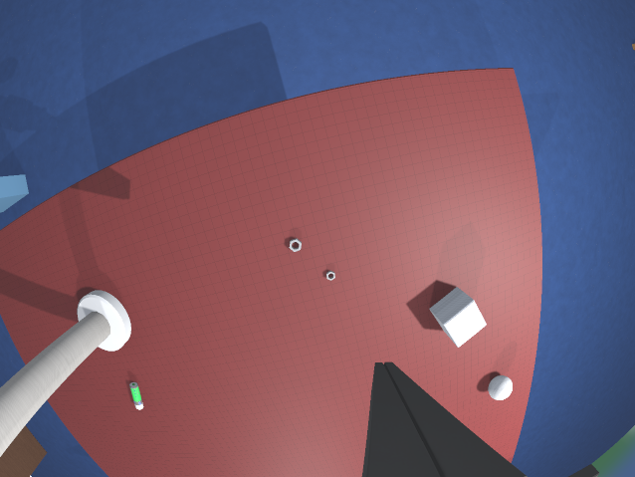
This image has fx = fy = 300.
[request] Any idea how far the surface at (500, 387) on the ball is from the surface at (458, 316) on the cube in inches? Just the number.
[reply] 7.7
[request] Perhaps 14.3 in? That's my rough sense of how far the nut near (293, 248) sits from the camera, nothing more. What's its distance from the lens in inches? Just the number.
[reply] 13.2
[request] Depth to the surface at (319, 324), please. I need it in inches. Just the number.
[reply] 14.3
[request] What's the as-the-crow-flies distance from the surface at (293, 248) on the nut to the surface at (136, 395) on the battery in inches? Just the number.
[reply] 13.7
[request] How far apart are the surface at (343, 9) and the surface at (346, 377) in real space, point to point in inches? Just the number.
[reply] 51.8
